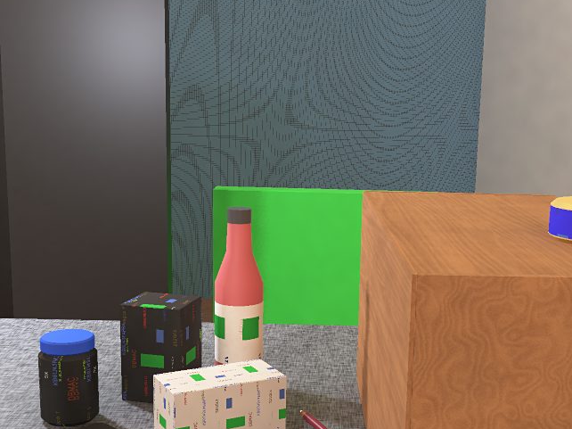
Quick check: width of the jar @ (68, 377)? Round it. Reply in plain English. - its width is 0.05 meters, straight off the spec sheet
That's given as 0.05 meters.
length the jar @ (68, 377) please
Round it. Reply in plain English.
0.09 meters.
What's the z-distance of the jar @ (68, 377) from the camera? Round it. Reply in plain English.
Depth: 0.76 meters.
